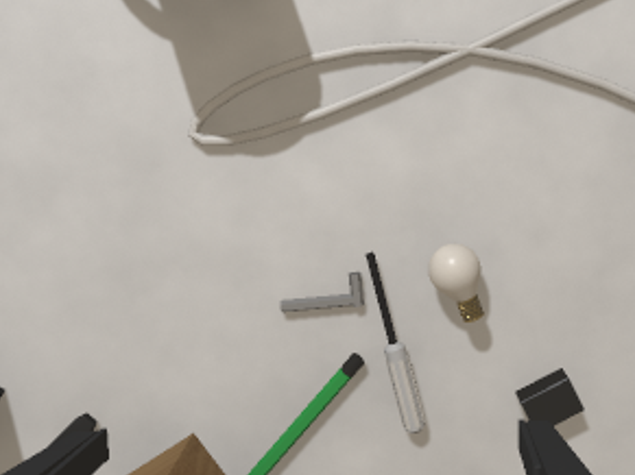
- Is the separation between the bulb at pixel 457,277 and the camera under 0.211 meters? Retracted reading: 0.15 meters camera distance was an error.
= No.
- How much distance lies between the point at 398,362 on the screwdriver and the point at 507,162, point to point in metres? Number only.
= 0.139
